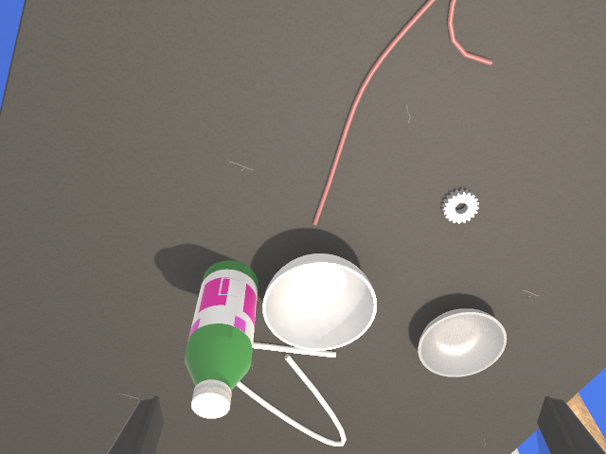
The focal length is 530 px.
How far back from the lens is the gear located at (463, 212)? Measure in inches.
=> 19.7 inches
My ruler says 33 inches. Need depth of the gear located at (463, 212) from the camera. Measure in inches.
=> 33 inches
